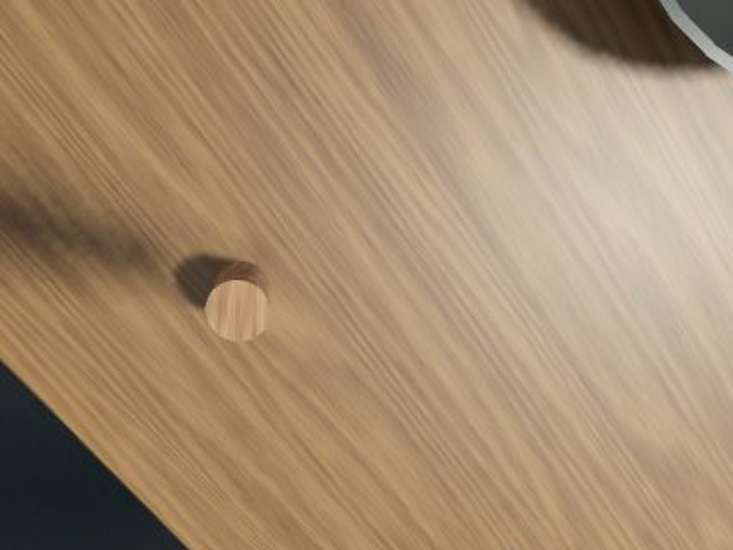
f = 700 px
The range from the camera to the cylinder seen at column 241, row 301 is 9 in.
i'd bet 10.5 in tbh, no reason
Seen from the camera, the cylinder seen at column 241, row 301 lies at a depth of 9 in.
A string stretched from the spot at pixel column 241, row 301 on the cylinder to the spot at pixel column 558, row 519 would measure 6.5 in.
